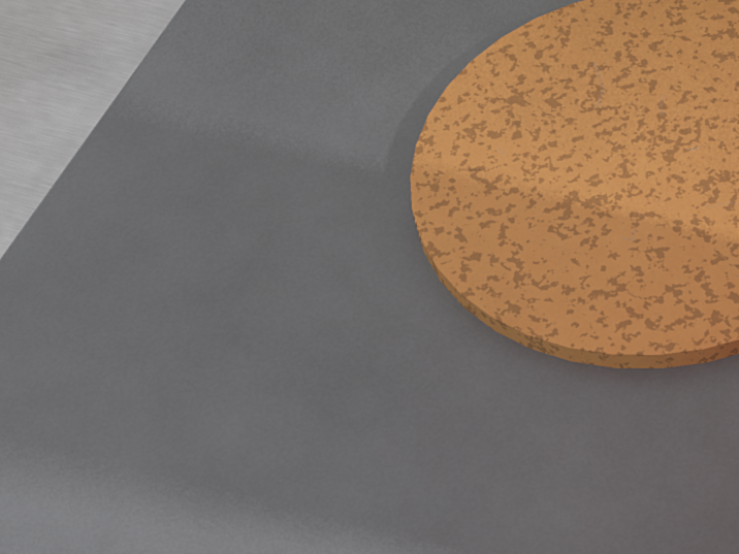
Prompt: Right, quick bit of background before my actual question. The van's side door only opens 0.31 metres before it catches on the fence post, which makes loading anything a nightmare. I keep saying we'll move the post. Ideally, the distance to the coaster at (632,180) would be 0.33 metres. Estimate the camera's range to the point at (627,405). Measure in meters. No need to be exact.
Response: 0.42 metres

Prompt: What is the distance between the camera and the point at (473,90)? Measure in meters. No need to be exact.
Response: 0.47 metres

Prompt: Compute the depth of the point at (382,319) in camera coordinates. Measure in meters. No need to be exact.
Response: 0.44 metres

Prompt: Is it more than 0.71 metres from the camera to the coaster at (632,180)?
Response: no

